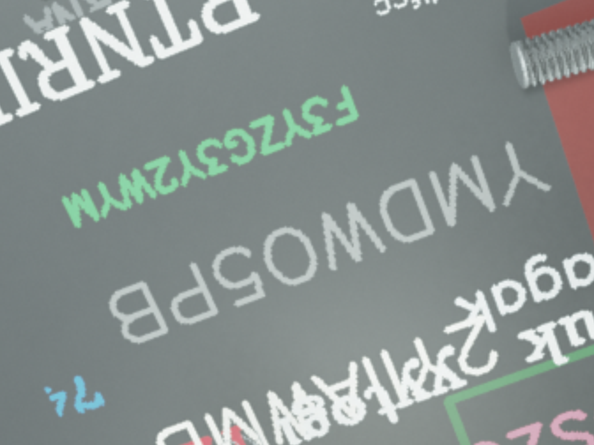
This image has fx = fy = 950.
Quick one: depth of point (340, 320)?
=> 34.2 cm
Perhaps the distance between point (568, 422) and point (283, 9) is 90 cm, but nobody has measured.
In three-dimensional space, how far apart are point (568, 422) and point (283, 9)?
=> 18.6 cm
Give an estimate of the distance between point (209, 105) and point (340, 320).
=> 9.1 cm
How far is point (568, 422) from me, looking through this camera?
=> 35.7 cm
